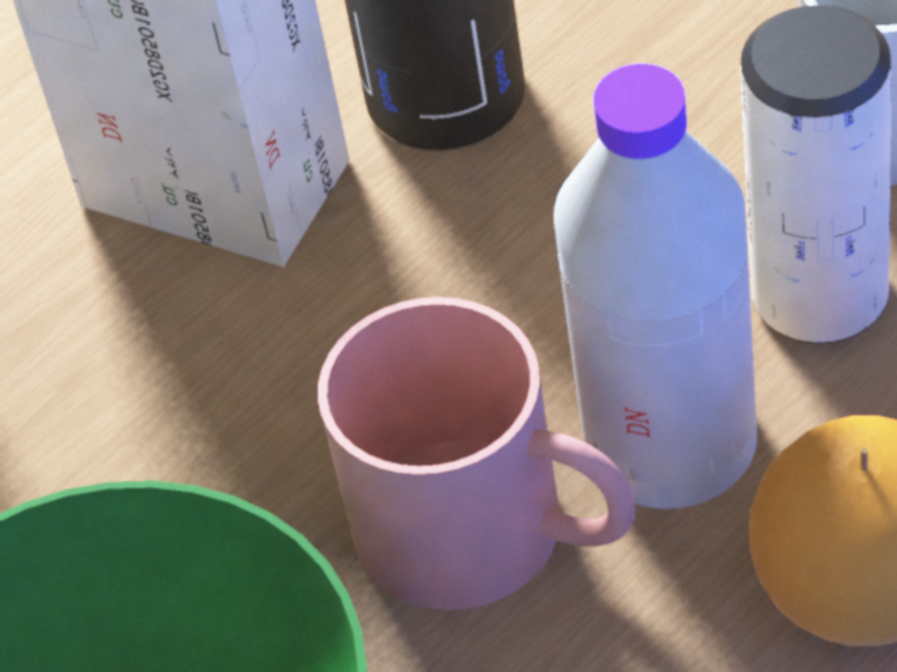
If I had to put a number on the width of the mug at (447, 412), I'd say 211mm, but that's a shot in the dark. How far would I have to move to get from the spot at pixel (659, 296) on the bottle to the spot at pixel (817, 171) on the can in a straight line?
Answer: 93mm
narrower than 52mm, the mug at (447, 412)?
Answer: no
